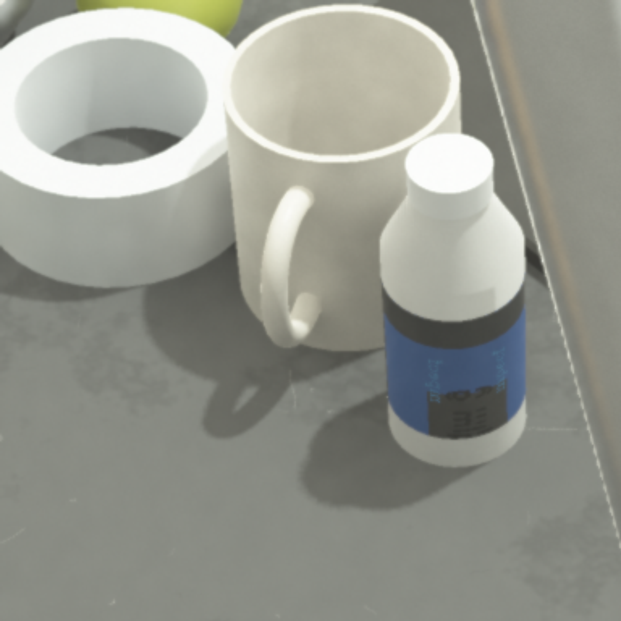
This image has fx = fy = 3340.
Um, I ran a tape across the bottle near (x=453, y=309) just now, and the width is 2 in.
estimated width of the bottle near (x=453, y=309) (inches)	2
